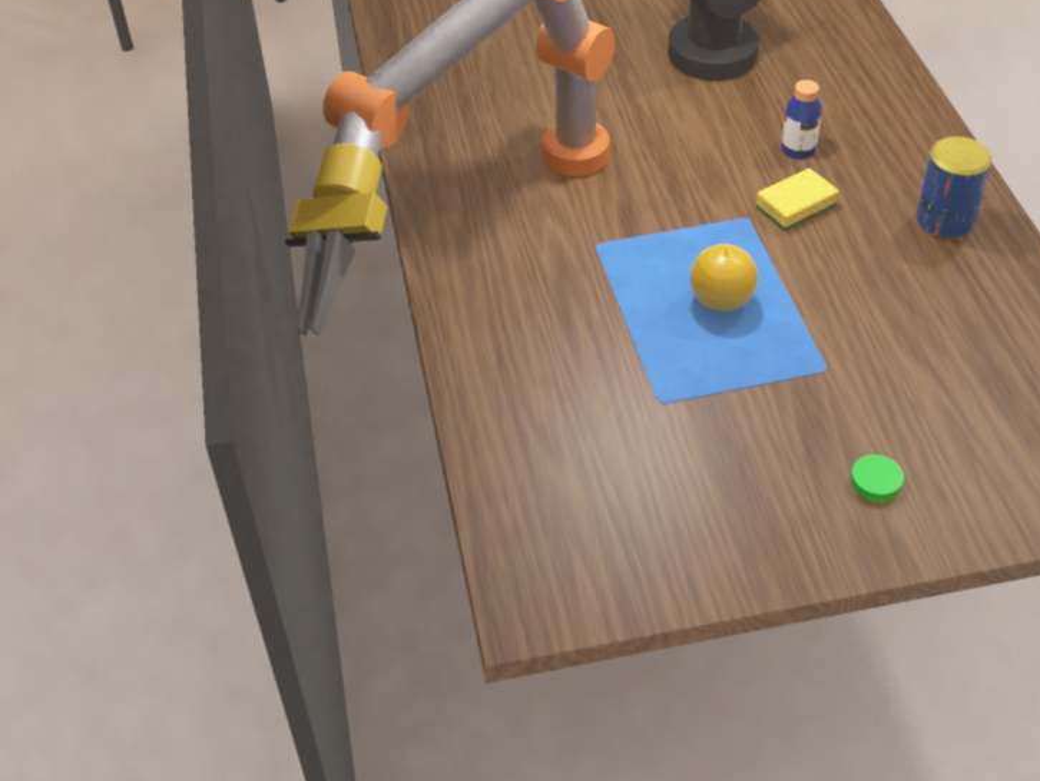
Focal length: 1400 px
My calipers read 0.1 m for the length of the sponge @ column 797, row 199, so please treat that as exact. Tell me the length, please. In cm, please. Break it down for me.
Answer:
Real size = 10.0 cm, as given
There's nothing to calculate: the length is 10.0 cm.
